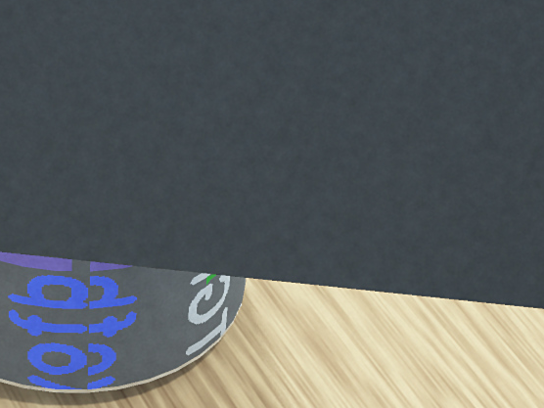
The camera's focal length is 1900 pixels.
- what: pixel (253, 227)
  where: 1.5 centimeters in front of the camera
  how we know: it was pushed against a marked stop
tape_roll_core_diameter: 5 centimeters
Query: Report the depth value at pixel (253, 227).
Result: It looks closer to 21 centimeters, so I'd double-check that 1.5 centimeters.
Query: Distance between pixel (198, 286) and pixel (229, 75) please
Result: 18 centimeters
